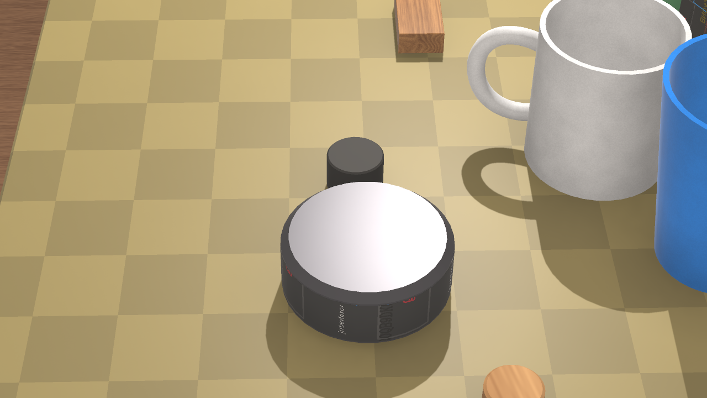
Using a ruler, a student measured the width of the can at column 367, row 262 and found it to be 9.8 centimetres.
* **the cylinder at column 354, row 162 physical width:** 3.5 centimetres
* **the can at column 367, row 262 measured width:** 9.8 centimetres
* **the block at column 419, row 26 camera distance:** 96.5 centimetres
